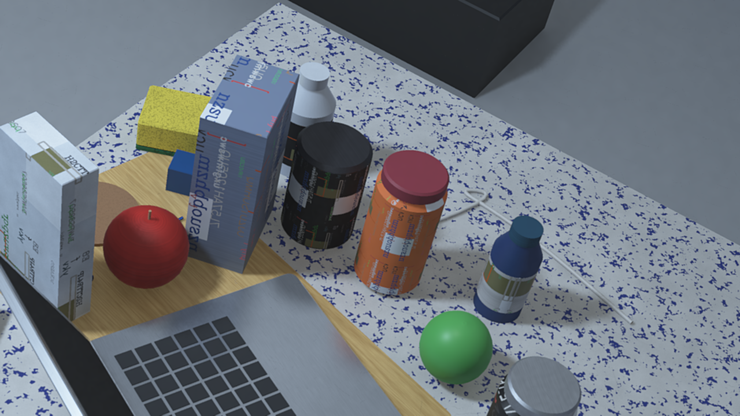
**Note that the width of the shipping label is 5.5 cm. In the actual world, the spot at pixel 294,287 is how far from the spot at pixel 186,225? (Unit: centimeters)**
11.6 cm

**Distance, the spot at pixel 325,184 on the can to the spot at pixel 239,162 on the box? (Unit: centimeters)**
10.5 cm

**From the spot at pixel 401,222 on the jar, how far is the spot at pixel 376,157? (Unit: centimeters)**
22.9 cm

